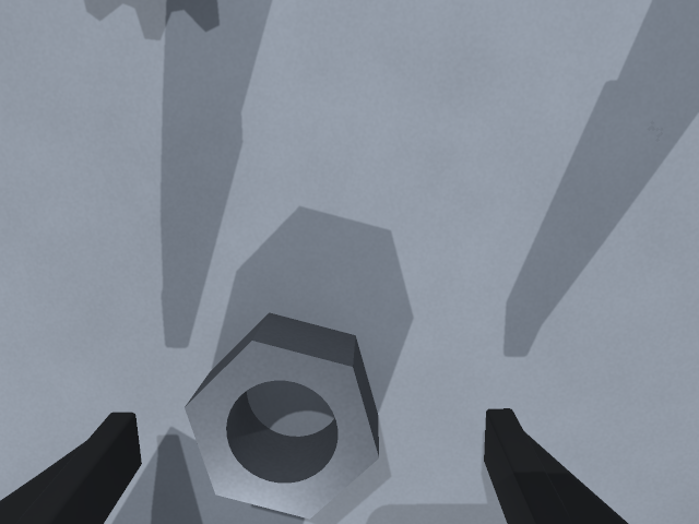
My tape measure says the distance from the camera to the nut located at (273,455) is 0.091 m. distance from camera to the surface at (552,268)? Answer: ~0.09 m
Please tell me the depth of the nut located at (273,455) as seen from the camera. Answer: 0.091 m
